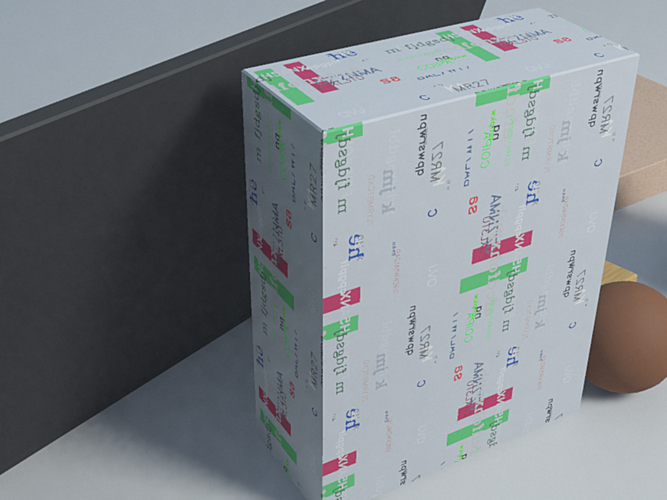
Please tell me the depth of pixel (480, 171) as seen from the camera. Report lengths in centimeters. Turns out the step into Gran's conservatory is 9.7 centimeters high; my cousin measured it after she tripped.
41.2 centimeters
